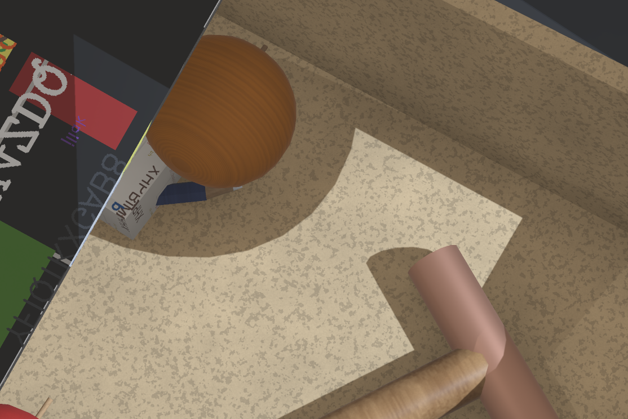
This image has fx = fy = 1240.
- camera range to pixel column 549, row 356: 58.2 cm
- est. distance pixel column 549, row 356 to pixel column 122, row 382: 20.1 cm
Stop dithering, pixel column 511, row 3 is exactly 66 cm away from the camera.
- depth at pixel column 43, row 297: 45.4 cm
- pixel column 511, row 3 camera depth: 66 cm
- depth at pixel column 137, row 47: 46.6 cm
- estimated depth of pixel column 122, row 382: 58 cm
